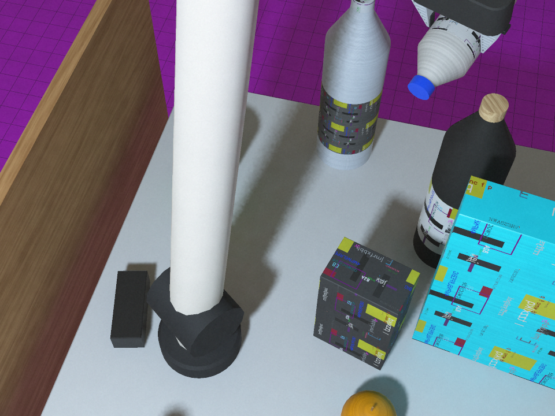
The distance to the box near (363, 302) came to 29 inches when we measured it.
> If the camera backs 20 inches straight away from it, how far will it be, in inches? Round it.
49 inches
